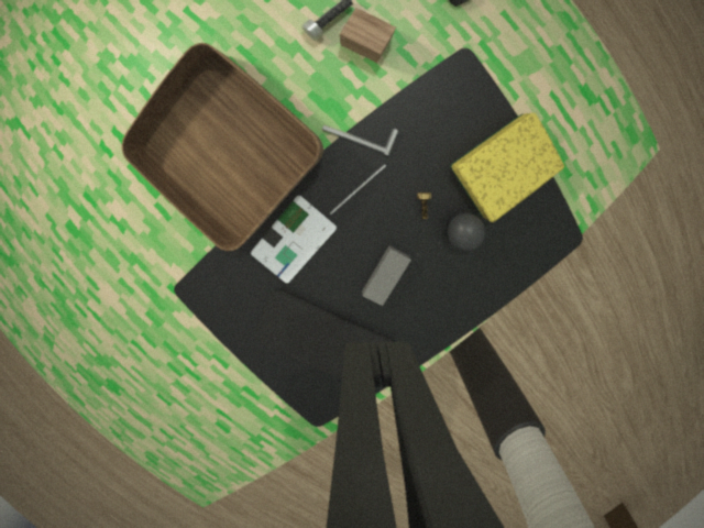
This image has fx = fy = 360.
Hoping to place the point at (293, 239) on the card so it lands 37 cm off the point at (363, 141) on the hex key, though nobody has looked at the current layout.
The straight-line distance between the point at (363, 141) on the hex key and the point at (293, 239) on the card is 13 cm.
